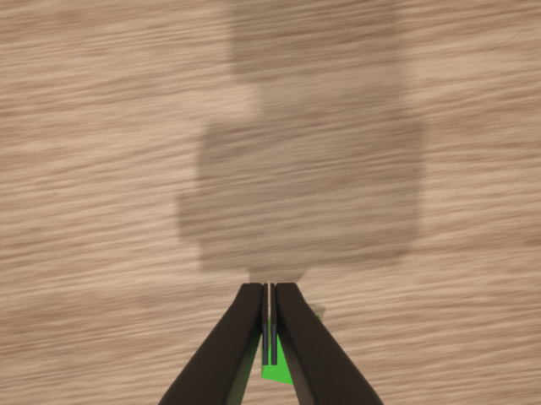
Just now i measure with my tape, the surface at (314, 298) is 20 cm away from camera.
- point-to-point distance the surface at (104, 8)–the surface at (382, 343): 22.8 cm
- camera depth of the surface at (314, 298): 20 cm
